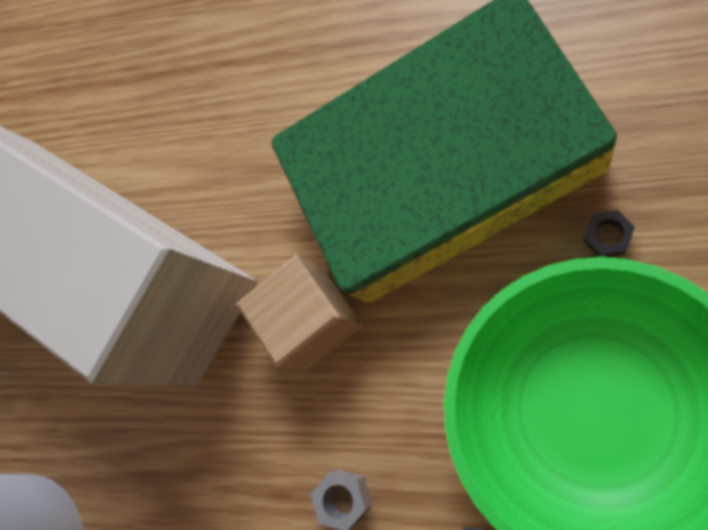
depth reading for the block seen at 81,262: 180 millimetres
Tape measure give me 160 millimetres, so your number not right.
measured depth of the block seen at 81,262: 160 millimetres
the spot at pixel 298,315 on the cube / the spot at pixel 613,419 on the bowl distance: 87 millimetres
